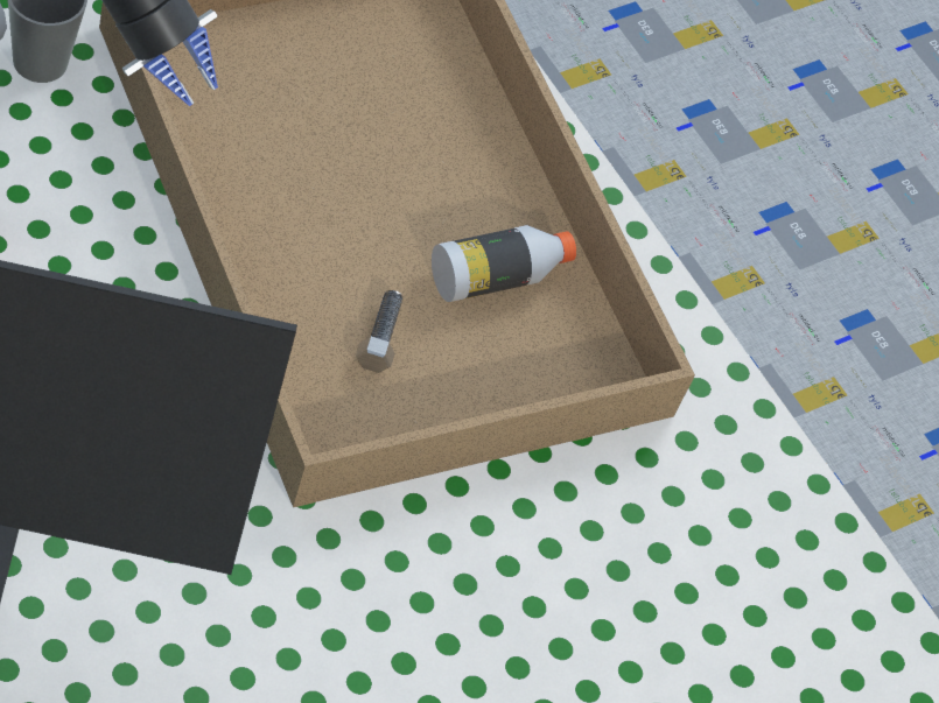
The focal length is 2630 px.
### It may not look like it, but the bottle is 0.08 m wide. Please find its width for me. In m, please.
0.08 m

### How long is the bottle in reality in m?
0.21 m

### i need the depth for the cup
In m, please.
3.77 m

